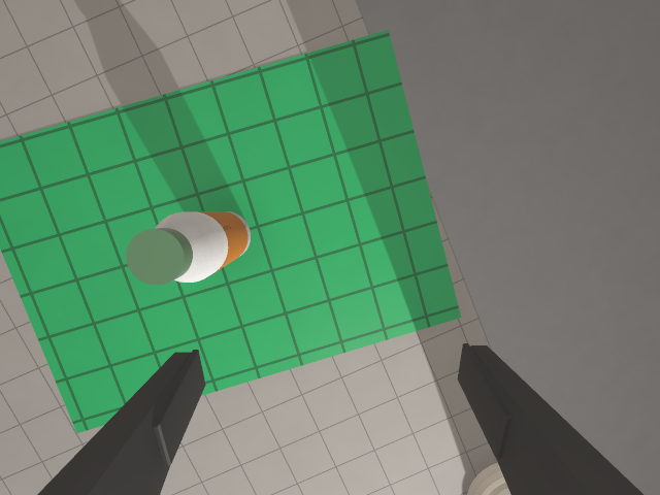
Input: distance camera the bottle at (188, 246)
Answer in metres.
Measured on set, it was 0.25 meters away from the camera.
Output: 0.25 m.
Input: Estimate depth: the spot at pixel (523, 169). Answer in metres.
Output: The depth is 1.369 m.
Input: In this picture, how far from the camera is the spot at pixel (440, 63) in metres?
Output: That's 1.308 m.
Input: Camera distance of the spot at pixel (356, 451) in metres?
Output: That's 0.476 m.
